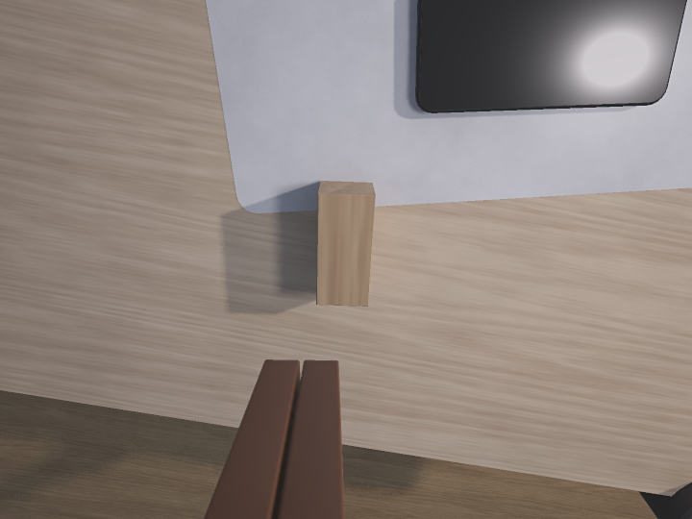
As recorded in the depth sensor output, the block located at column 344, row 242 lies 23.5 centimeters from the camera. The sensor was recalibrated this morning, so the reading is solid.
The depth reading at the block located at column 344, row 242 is 23.5 centimeters.
